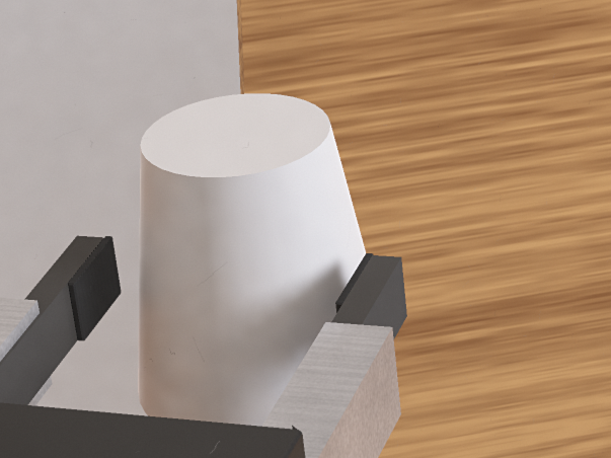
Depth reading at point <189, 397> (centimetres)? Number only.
71.2
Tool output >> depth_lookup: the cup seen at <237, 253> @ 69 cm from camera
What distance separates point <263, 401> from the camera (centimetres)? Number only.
70.5
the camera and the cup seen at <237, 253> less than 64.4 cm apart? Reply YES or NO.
NO
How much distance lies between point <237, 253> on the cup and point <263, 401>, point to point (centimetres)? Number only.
4.5
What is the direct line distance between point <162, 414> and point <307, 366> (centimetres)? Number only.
9.4
